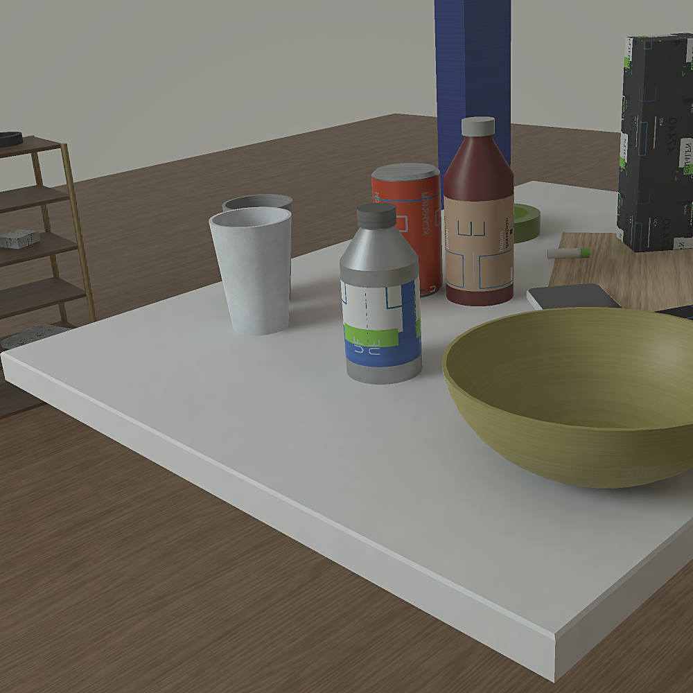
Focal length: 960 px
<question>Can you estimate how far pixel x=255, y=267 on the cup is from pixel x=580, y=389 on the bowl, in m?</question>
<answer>~0.308 m</answer>
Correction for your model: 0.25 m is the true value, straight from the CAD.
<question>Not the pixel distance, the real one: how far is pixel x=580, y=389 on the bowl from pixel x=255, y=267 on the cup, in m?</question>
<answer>0.25 m</answer>
